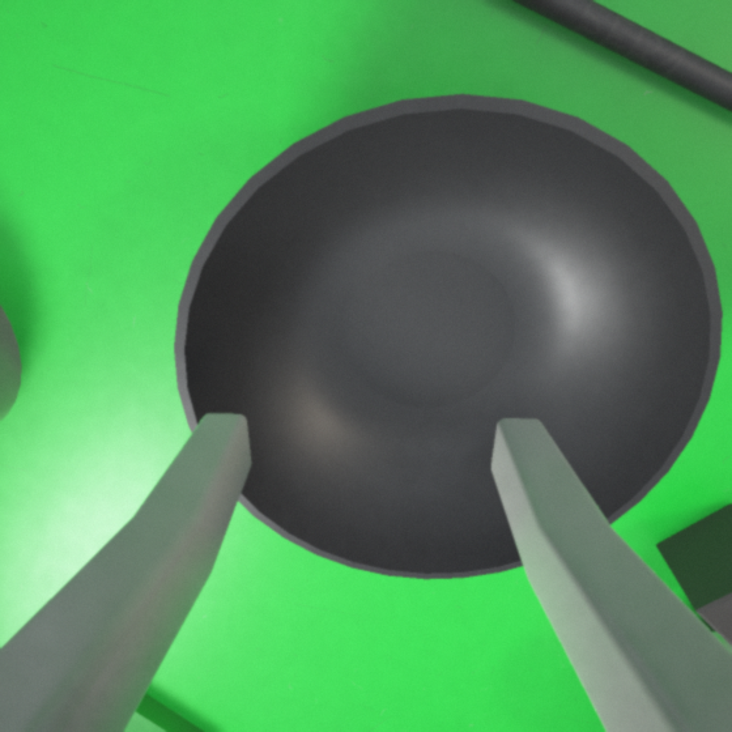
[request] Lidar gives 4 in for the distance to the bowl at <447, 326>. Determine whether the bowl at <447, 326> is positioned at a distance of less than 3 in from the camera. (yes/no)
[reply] no
